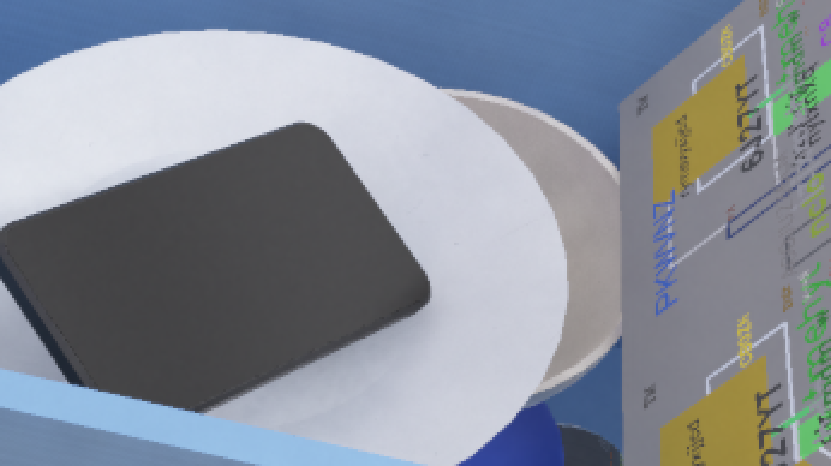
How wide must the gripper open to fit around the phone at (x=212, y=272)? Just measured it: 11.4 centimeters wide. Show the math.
Real size ≈ 11.4 cm (as stated)
Answer: 11.4 cm
